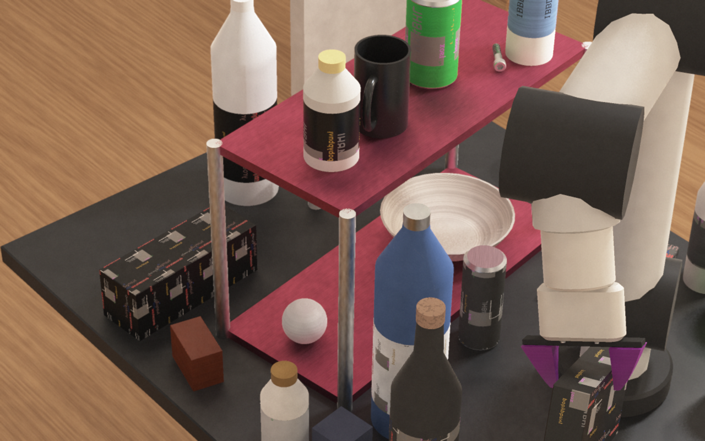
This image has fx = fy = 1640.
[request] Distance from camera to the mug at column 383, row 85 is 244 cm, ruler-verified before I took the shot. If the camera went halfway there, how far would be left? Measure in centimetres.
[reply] That comes to 122 cm.
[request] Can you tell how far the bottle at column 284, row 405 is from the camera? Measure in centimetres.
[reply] The distance from the camera to the bottle at column 284, row 405 is 240 cm.
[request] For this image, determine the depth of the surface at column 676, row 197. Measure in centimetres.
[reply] Measured from the camera, the surface at column 676, row 197 is 452 cm away.
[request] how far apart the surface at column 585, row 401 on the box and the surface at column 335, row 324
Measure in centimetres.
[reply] Straight-line distance, the surface at column 585, row 401 on the box to the surface at column 335, row 324: 79 cm.
